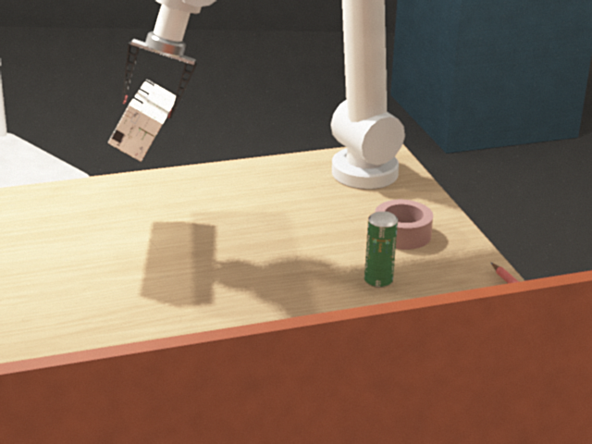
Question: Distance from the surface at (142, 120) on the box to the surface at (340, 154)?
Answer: Looks like 0.59 meters.

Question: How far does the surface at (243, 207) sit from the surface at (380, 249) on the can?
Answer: 0.4 meters or so.

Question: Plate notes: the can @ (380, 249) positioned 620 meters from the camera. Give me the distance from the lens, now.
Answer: I think there's been a mix-up: it looks like 2.08 meters, not 620 meters.

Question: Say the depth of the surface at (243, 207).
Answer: Somewhere near 2.37 meters.

